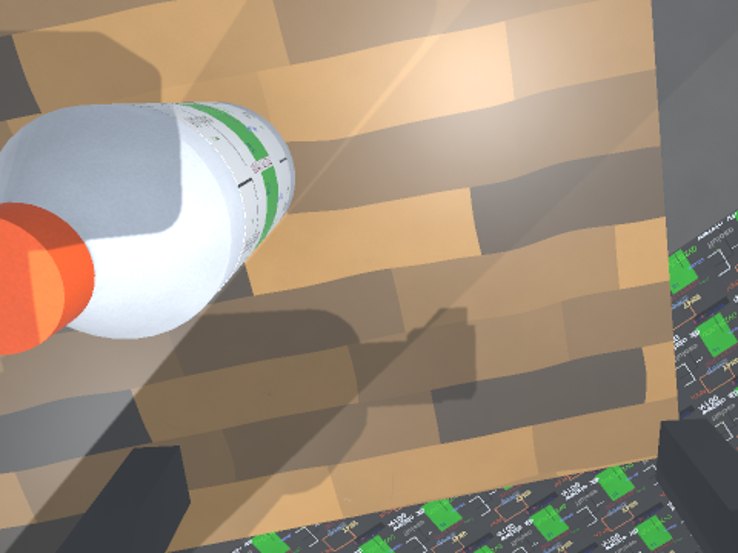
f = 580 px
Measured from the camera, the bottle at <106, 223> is 14.5 centimeters away.
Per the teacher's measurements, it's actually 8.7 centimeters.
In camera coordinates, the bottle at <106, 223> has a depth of 8.7 centimeters.
